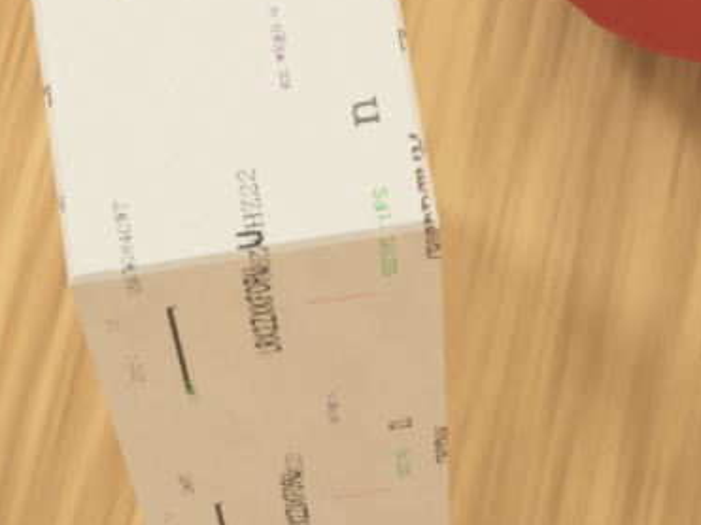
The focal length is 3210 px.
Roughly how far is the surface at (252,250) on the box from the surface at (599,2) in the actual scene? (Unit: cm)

About 17.6 cm

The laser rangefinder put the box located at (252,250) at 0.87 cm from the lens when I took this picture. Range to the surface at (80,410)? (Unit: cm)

About 53.4 cm

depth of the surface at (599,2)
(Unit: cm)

About 51.9 cm

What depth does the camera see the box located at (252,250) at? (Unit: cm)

About 35.5 cm, going by the photo. Is 0.87 cm a typo?

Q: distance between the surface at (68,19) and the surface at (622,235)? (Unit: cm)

About 19.4 cm

